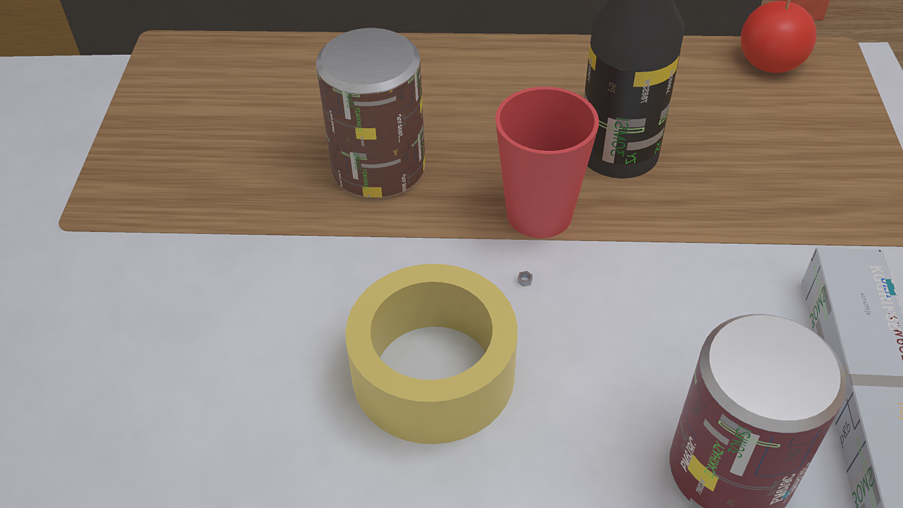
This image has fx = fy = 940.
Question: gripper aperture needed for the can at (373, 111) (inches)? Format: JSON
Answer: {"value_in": 2.8}

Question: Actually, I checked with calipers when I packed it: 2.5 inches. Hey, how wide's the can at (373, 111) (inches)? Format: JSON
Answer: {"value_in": 2.5}

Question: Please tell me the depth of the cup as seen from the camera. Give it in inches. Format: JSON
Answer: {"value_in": 22.2}

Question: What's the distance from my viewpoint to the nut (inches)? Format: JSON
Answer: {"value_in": 23.4}

